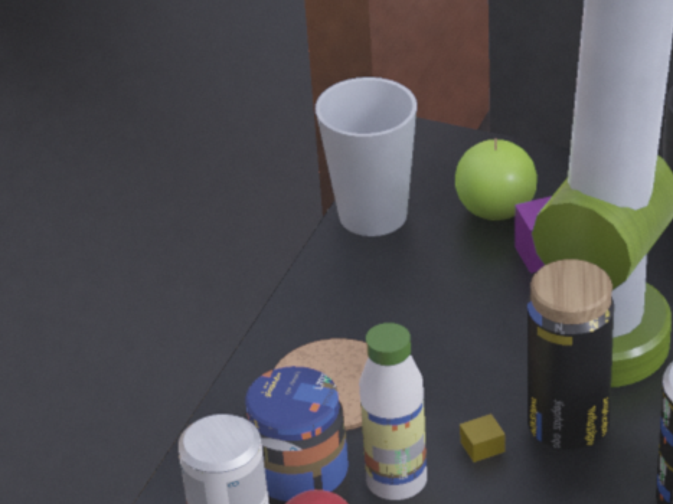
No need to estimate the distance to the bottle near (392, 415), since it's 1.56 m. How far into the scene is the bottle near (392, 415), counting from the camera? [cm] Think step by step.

Distance = 156.0 cm (from the question)
No estimate is needed, so the answer is 156.0 cm.
